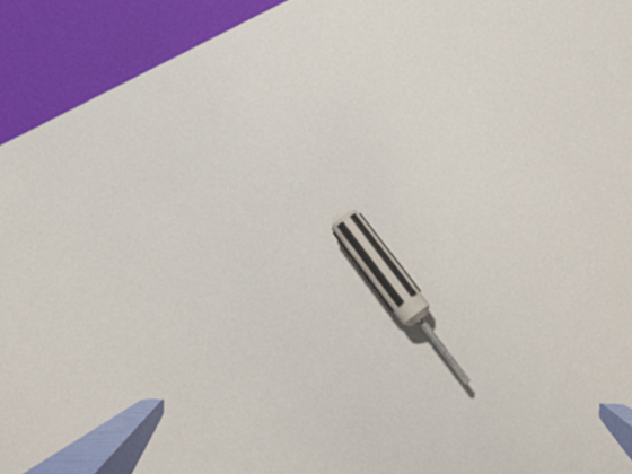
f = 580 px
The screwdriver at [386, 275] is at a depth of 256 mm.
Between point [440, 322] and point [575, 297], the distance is 60 mm.
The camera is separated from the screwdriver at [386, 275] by 256 mm.
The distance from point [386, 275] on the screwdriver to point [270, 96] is 114 mm.
